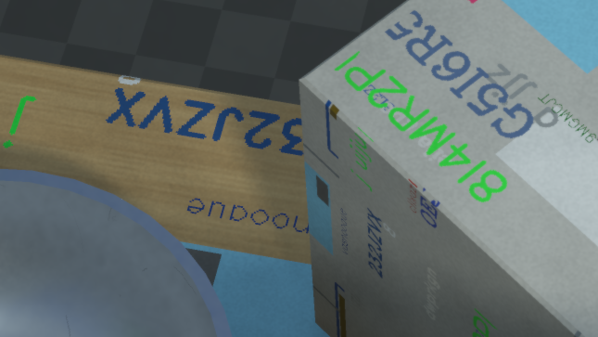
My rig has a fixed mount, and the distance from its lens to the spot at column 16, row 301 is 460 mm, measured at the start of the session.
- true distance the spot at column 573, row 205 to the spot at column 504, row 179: 12 mm
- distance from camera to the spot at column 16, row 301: 460 mm
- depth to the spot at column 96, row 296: 456 mm
